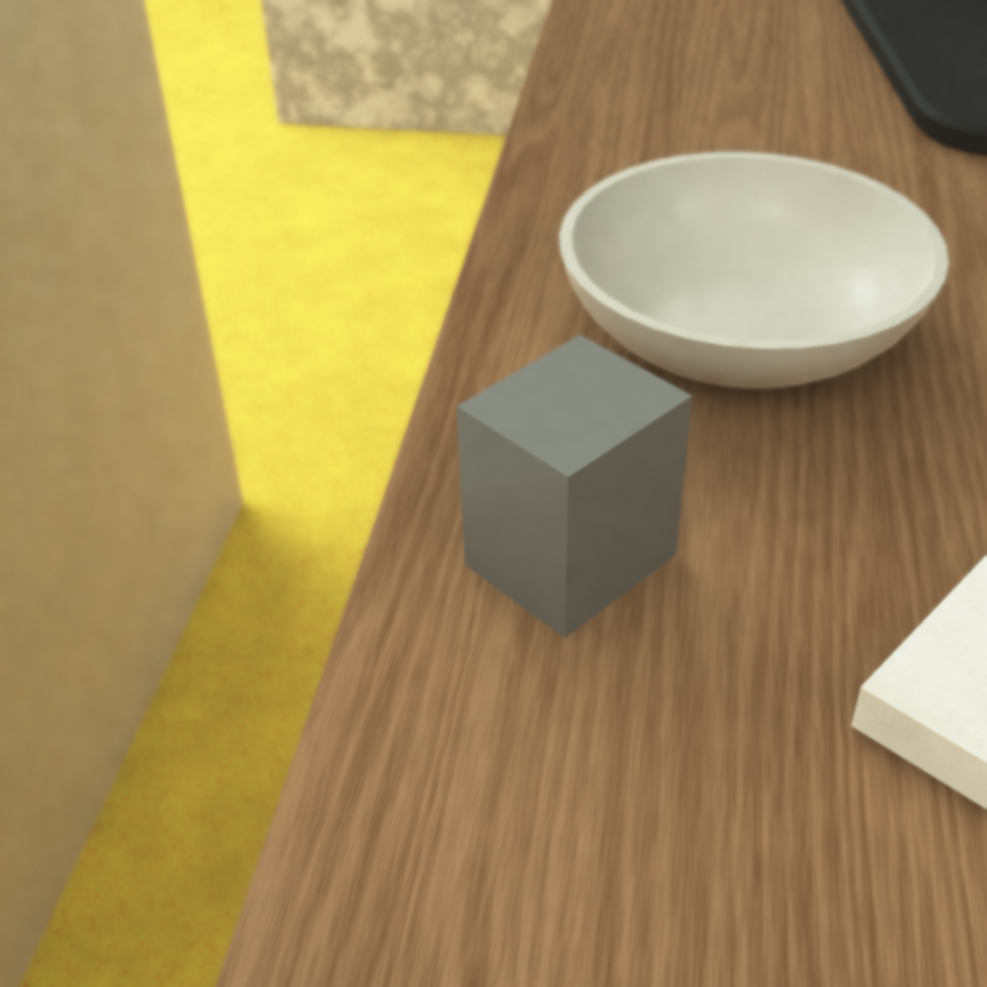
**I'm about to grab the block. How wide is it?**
Close to 0.046 m.

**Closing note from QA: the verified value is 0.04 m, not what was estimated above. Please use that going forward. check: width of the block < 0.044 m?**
Yep.

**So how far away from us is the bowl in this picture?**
Depth: 0.314 m.

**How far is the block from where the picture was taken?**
0.206 m.

